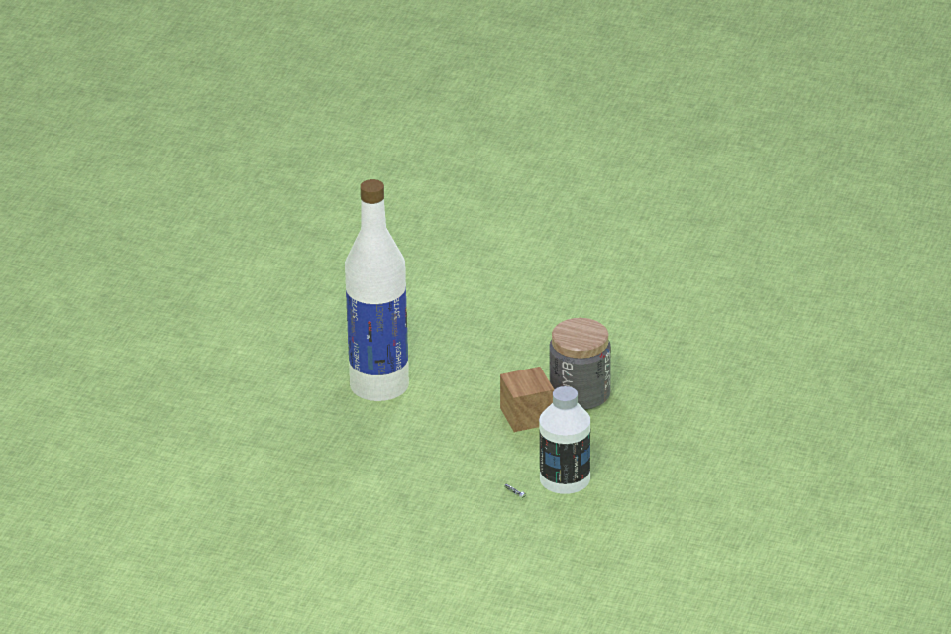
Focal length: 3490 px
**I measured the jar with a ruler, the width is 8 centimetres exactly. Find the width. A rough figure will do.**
8 centimetres.

